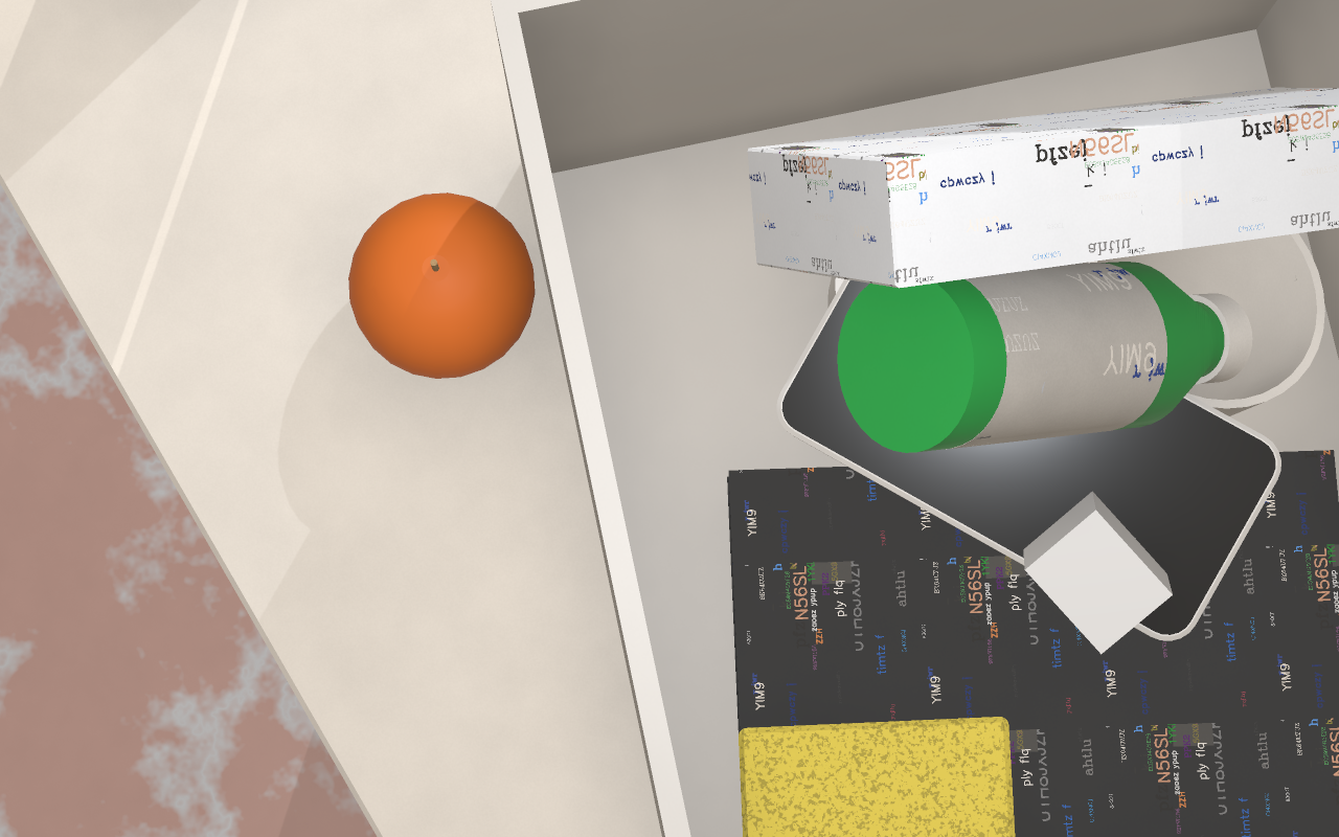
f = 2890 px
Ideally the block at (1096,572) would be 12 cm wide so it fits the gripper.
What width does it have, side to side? Something like 4.2 cm.
